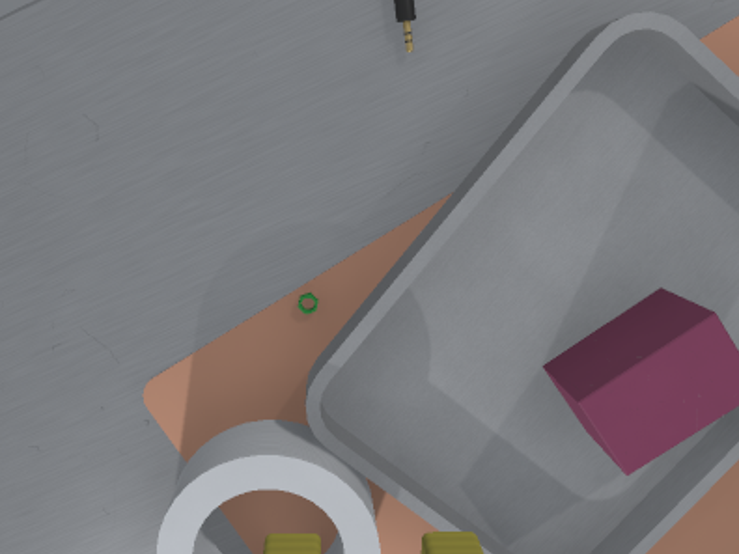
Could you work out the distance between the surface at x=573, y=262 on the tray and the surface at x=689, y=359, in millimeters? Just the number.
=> 78
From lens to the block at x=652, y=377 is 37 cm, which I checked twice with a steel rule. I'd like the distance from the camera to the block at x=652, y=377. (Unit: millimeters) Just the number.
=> 370
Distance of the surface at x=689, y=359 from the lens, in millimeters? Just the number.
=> 370
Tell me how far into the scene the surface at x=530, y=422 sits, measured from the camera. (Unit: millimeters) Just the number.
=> 433
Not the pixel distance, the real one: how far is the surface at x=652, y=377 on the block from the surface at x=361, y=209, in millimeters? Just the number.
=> 161
